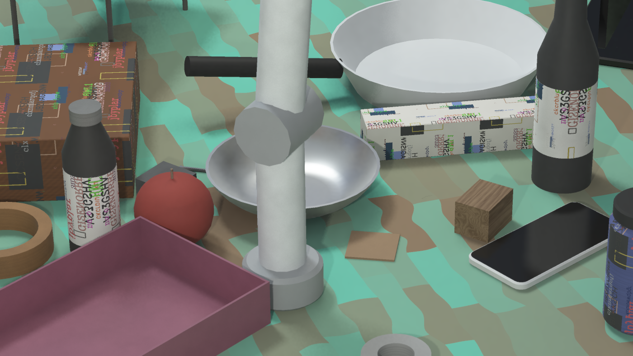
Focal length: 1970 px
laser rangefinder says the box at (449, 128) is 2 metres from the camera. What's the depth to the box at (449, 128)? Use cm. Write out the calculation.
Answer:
Distance from the camera ≈ 200.0 cm (as stated)
So the depth is 200.0 cm.
